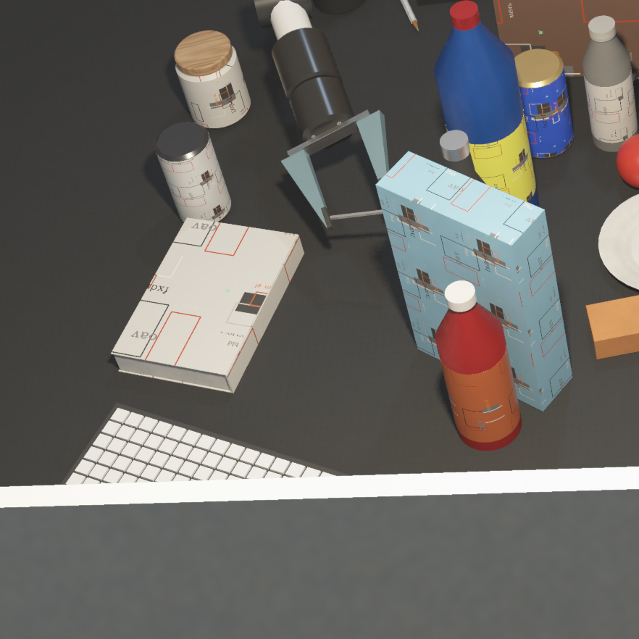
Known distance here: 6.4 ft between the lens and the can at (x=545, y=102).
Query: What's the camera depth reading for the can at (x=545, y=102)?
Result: 6.4 ft
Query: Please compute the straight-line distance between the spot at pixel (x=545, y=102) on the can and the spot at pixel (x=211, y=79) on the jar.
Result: 1.2 ft
